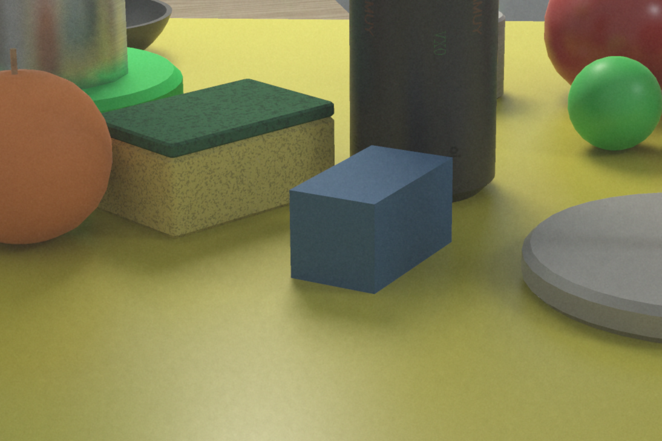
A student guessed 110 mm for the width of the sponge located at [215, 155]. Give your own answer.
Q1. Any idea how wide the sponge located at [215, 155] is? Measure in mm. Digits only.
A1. 99

